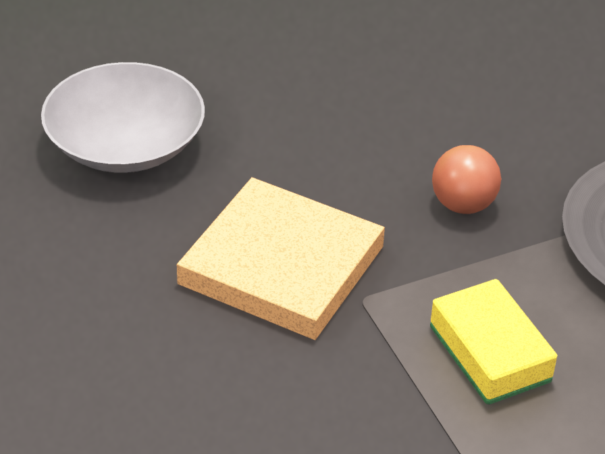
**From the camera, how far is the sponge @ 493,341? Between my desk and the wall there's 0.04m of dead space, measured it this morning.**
~1.31m.

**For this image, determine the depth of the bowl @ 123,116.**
~1.57m.

